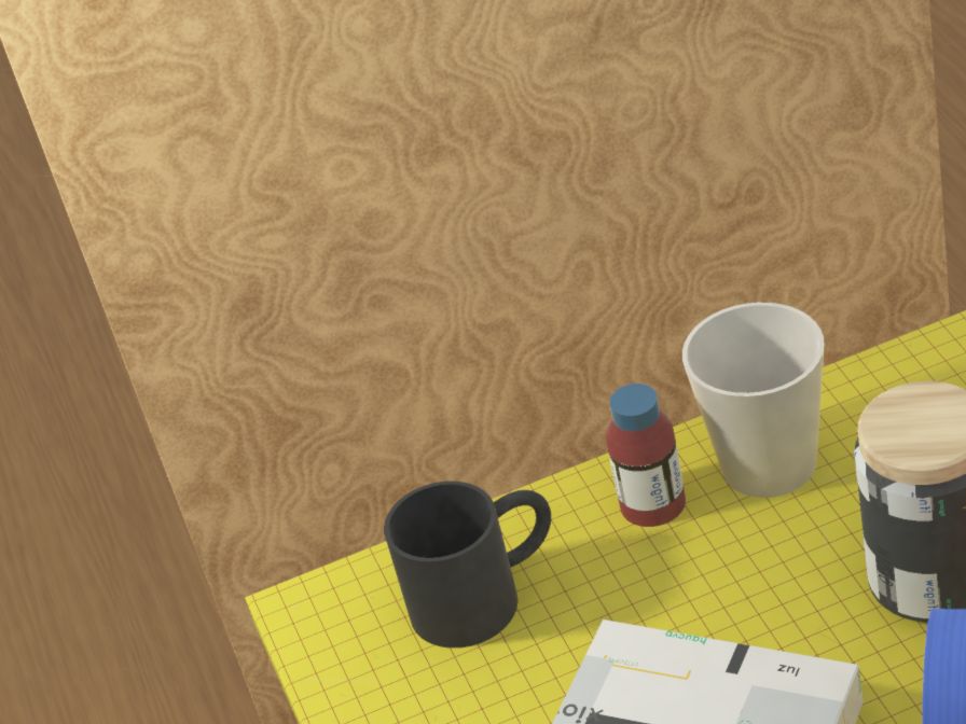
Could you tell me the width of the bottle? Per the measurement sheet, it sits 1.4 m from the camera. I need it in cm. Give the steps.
Depth = 140.0 cm (as stated)
Edges: (610, 461), (676, 448)
Apparent size = sqrt((676 - 610)^2 + (461 - 448)^2) = 67 px
Focal length ≈ 2390 px
Physical size = depth * apparent size / focal length = 140.0 * 67 / 2390 = 3.9 cm
